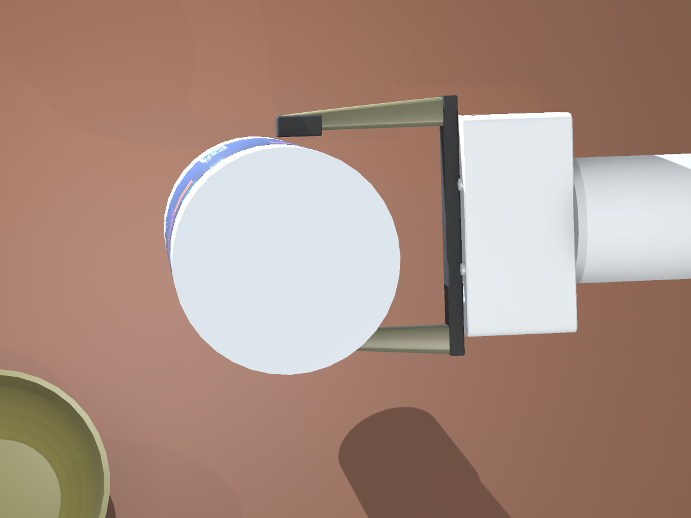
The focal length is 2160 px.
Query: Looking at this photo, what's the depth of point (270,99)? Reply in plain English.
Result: 1202 mm or so.
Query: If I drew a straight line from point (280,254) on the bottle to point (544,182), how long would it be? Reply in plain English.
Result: Somewhere around 178 mm.
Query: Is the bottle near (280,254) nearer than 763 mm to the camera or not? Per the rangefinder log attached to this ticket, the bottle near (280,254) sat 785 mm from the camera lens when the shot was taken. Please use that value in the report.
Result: No.
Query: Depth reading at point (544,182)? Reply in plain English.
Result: 942 mm.
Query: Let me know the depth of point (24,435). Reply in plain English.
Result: That's 1244 mm.
